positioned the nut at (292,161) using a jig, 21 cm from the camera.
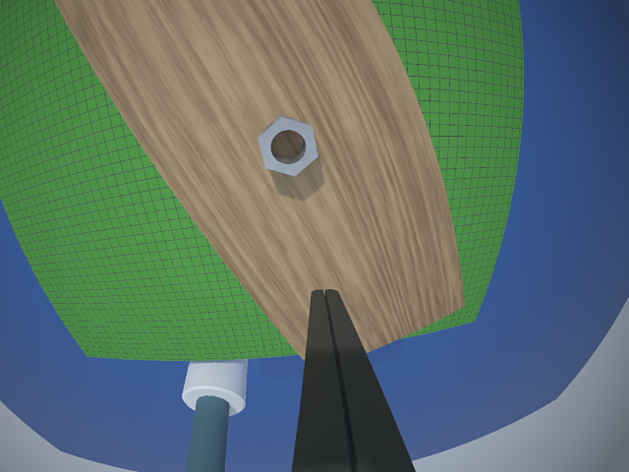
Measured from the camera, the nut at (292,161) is 21 cm away.
